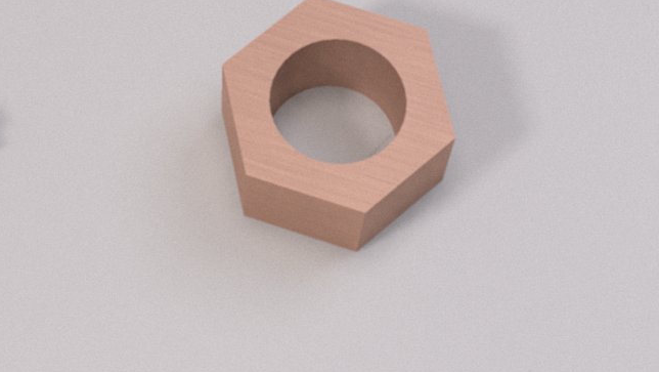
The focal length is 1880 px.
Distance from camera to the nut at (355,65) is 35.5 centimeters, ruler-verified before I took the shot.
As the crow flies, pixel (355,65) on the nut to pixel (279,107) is 1.8 centimeters.
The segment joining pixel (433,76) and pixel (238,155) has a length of 3.8 centimeters.
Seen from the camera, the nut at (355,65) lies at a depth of 35.5 centimeters.
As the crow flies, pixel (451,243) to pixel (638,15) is 6.2 centimeters.
